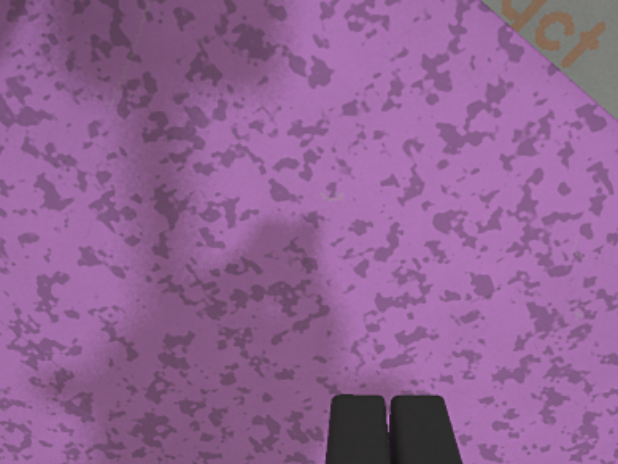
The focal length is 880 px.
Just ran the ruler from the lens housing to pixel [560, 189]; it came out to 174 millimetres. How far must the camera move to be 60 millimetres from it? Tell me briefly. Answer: Going by the figure you gave, it's 114 millimetres.
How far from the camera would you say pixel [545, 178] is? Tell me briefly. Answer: It's 173 millimetres away.
